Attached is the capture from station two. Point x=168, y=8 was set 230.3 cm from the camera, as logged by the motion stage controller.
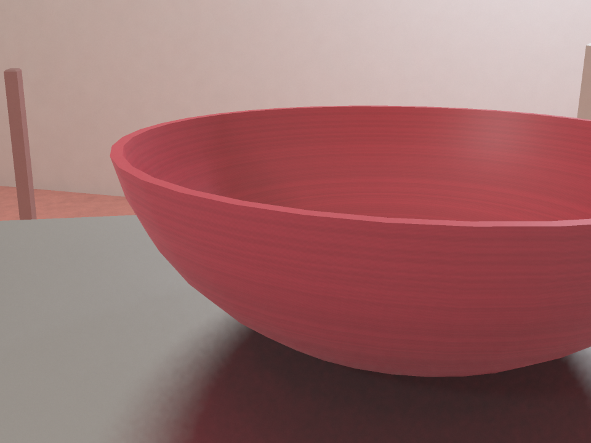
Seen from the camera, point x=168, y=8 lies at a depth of 230.3 cm.
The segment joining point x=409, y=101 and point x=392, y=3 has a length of 30.3 cm.
